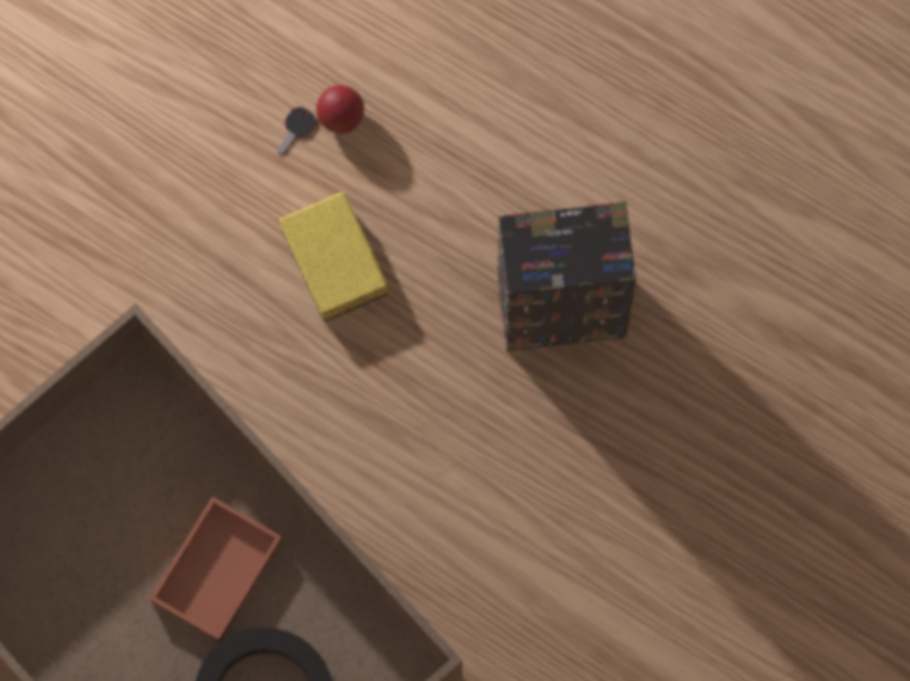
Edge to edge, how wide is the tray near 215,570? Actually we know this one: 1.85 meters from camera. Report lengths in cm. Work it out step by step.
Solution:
Distance ≈ 185.0 cm (as stated)
Edges: (180, 547), (249, 589)
Size in the image = √((249 - 180)² + (589 - 547)²) = 81 px
Focal length ≈ 3200 px
Actual size = distance × size in the image / focal length = 185.0 × 81 / 3200 = 4.7 cm
